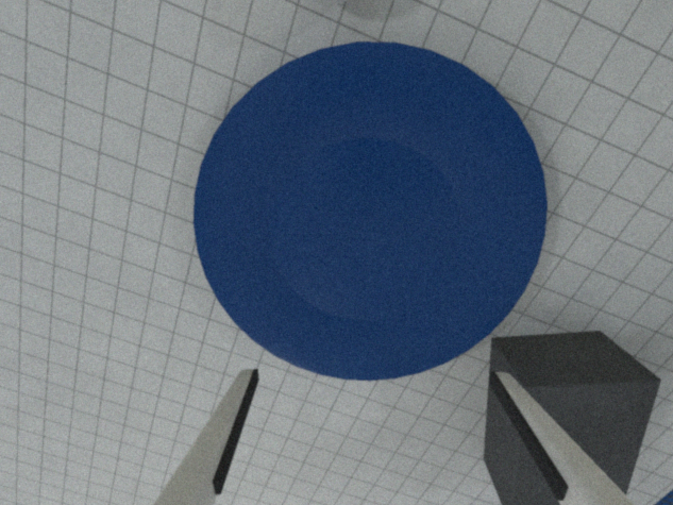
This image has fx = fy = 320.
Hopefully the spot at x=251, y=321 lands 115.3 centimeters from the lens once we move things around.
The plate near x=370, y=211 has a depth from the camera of 21.1 centimeters.
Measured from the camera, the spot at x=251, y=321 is 23.5 centimeters away.
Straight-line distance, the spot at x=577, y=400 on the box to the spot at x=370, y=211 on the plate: 17.5 centimeters.
